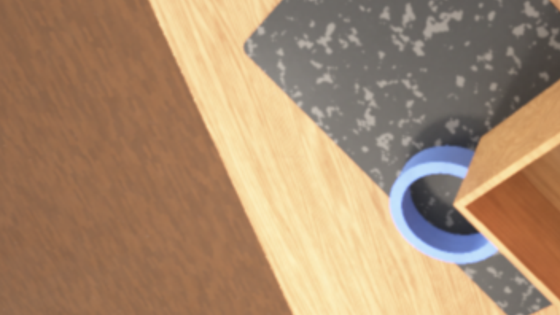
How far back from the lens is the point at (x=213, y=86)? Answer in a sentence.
The z-distance from the camera to the point at (x=213, y=86) is 58 centimetres.
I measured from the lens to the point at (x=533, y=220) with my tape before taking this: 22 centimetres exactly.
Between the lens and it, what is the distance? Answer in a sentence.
The point at (x=533, y=220) sits 22 centimetres from the camera.
